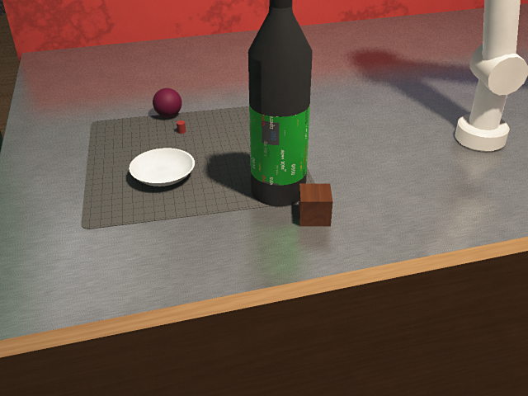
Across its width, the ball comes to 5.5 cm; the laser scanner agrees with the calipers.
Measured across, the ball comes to 5.5 cm.
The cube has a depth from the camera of 80.9 cm.
